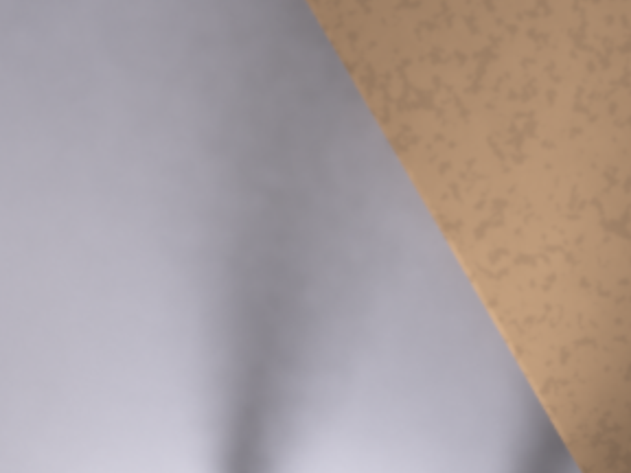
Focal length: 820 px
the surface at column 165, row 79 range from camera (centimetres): 13.8
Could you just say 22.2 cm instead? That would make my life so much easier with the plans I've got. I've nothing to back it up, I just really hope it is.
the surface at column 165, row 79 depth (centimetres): 13.8
